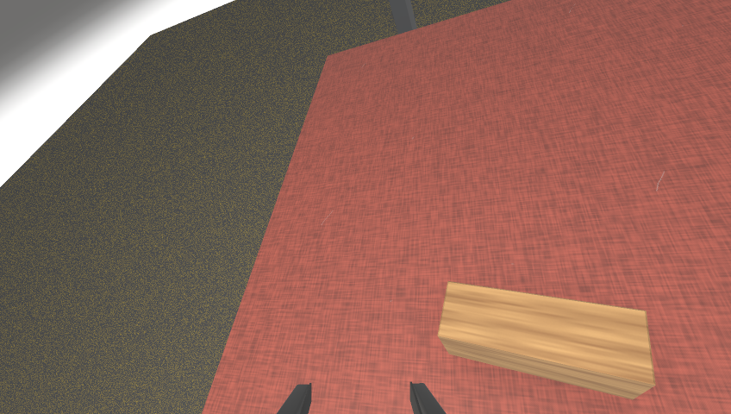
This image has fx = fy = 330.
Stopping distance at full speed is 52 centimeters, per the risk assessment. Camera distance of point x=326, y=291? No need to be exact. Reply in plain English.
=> The camera sees point x=326, y=291 at a depth of 31 centimeters.
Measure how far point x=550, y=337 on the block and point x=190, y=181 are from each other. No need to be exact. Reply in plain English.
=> Between point x=550, y=337 on the block and point x=190, y=181, the distance is 223 centimeters.
